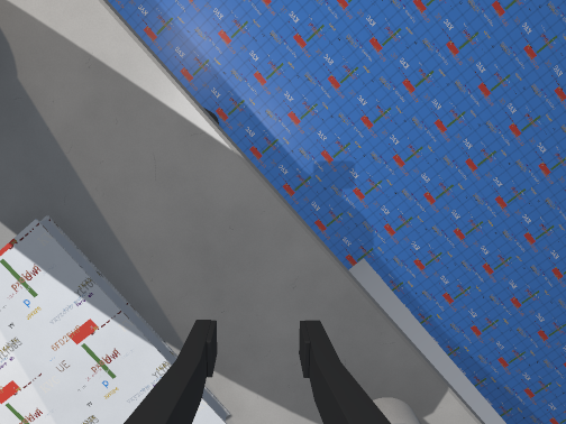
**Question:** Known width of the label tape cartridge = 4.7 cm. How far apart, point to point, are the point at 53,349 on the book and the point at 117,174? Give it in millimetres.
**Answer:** about 121 mm

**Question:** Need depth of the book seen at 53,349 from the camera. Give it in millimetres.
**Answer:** about 189 mm

